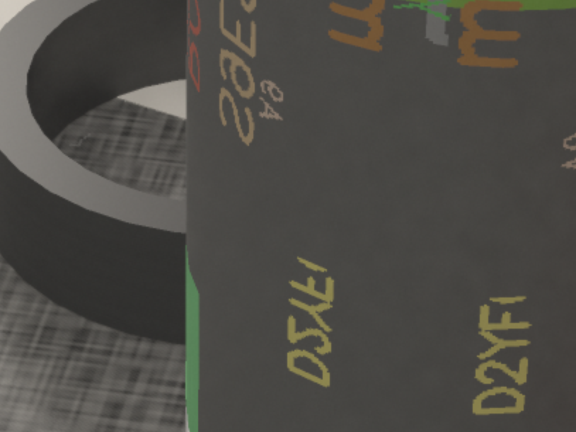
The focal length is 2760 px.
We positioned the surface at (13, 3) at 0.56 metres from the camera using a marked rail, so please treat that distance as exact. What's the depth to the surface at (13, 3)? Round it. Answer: That's 0.56 metres.
